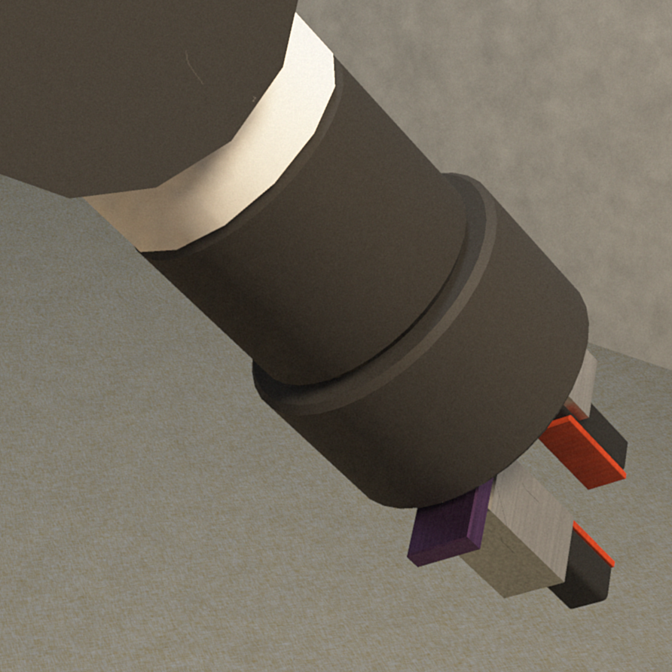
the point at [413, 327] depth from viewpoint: 49.5 centimetres
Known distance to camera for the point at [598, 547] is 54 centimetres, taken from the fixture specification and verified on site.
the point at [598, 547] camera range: 54 centimetres
